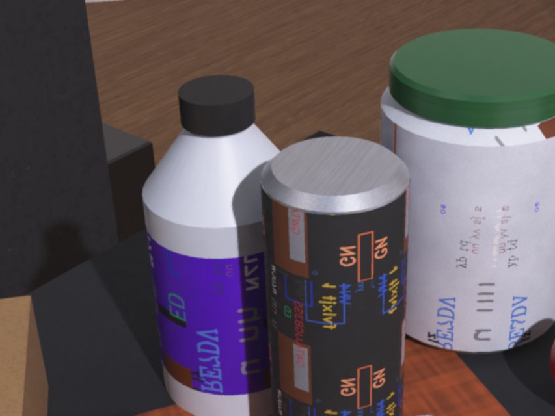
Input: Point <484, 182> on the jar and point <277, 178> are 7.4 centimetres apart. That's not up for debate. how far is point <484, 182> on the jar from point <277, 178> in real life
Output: 7.4 centimetres.
